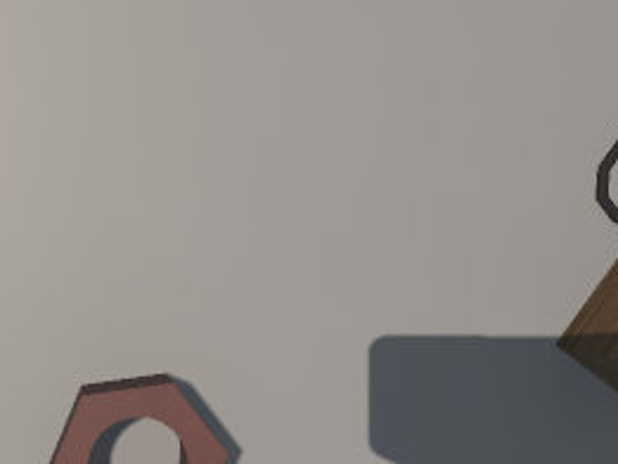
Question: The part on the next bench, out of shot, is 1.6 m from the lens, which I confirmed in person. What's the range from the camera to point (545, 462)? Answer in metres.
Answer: 0.321 m

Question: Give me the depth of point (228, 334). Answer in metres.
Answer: 0.304 m

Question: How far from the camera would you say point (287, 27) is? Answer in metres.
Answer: 0.307 m

